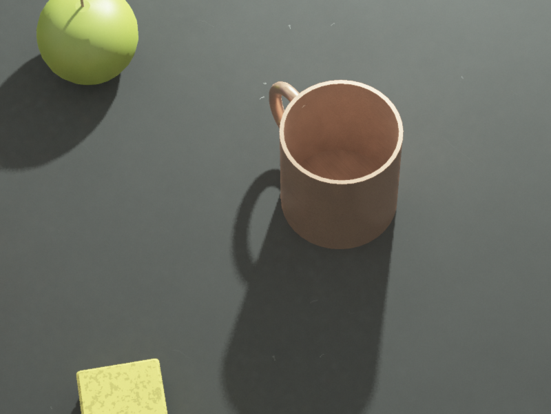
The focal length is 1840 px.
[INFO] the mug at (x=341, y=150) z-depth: 145 cm
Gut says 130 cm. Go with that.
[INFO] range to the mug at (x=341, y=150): 145 cm
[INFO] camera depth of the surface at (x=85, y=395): 131 cm
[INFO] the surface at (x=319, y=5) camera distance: 153 cm
